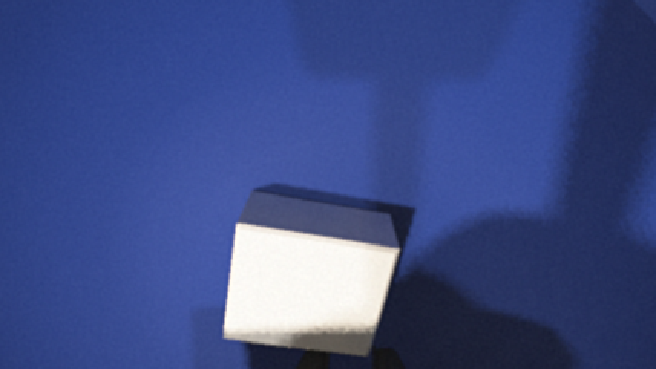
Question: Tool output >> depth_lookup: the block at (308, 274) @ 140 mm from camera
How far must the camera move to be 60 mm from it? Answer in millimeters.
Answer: 80 mm.

